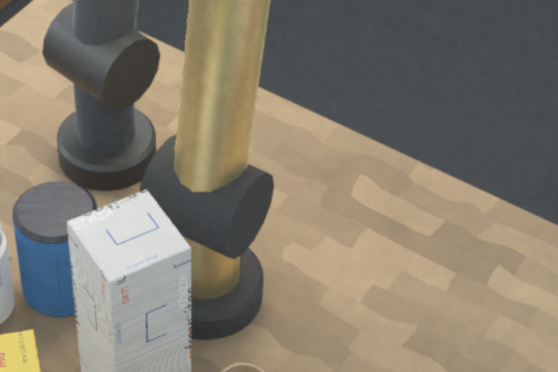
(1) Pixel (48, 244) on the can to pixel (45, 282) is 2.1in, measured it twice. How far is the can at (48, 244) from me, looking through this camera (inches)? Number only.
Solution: 50.1
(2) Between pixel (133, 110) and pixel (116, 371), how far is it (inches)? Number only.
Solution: 13.9
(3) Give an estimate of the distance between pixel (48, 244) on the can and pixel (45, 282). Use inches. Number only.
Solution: 2.1
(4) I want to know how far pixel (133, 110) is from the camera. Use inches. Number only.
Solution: 56.8
